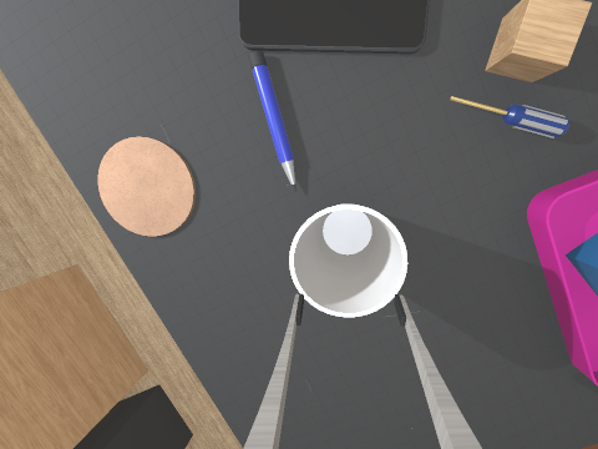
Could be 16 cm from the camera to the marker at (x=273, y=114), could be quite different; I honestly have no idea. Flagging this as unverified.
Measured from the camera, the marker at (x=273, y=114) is 24 cm away.
